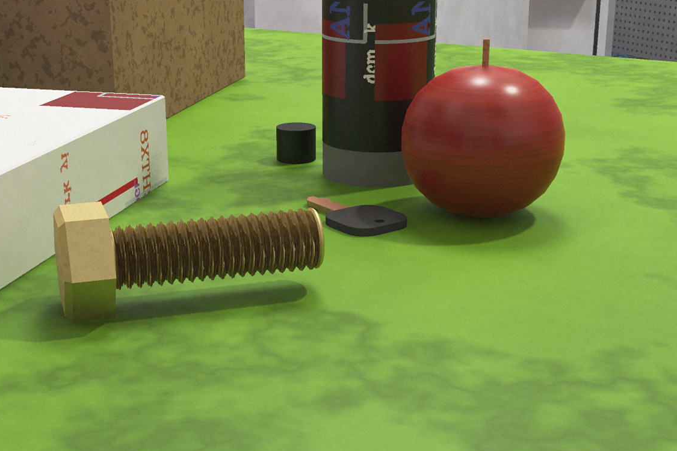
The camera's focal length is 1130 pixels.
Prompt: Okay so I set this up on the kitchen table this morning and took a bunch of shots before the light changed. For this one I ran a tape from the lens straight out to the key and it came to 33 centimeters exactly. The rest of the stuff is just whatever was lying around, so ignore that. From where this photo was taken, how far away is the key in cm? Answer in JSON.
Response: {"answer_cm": 33}

